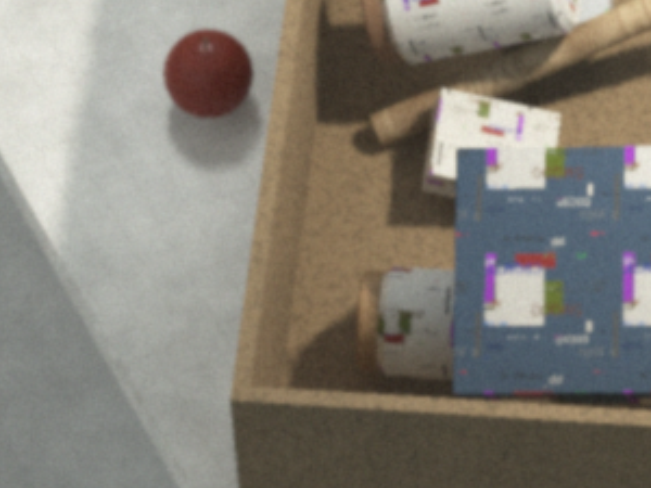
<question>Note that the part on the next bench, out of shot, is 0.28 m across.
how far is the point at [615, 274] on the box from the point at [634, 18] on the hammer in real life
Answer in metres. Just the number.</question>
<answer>0.28</answer>
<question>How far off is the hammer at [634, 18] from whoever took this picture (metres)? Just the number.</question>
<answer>3.82</answer>
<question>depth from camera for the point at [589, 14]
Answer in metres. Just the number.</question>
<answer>3.85</answer>
